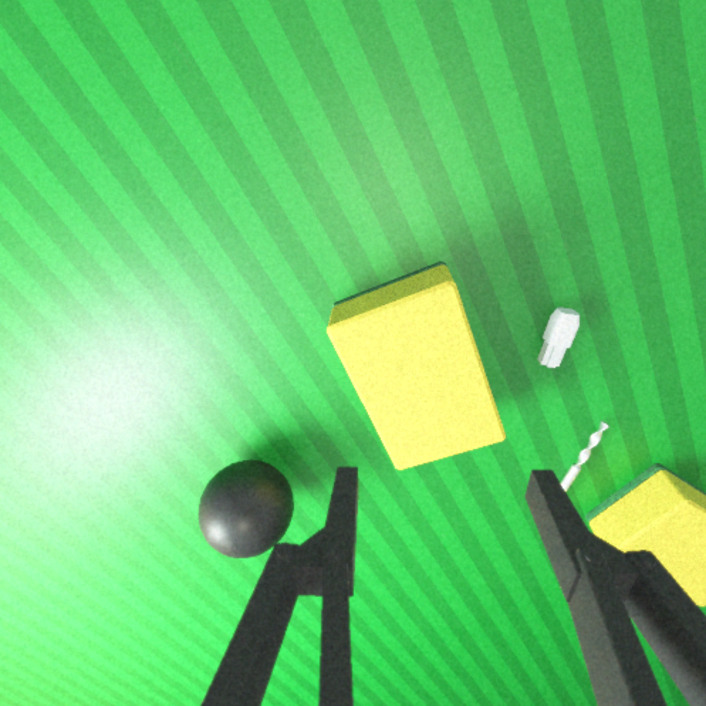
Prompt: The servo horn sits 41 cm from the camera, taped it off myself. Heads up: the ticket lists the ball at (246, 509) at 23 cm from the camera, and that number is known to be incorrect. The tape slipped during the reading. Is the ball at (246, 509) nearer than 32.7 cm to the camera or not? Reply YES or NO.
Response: YES

